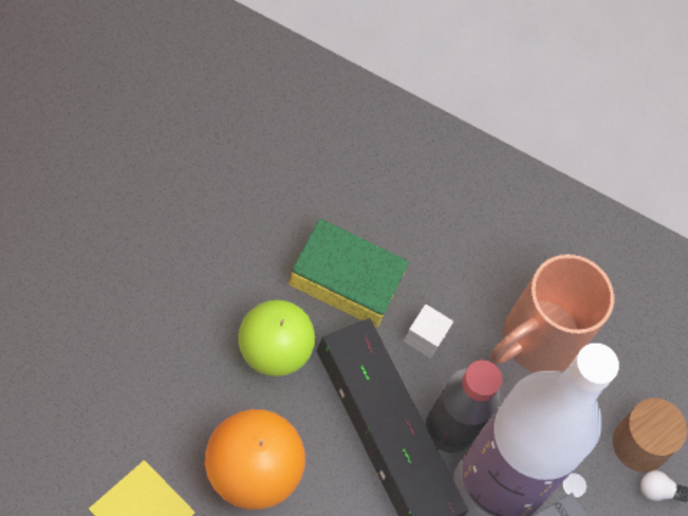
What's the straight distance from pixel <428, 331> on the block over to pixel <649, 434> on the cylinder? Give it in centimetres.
21 centimetres

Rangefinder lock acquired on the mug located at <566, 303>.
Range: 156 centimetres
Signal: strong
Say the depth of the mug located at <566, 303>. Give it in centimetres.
156 centimetres

